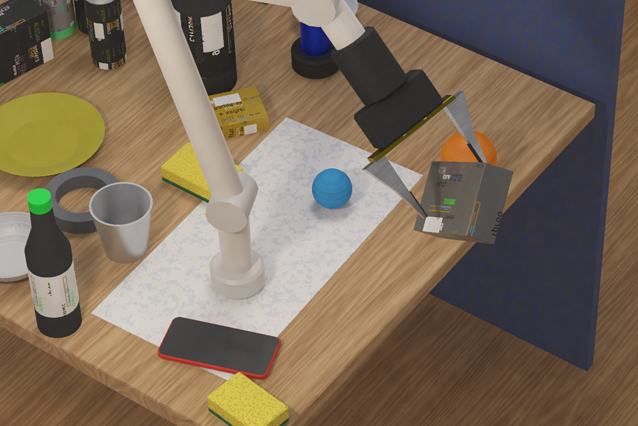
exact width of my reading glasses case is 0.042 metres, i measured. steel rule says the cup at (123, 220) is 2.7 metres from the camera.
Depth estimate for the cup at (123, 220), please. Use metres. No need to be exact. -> That's given as 2.7 metres.
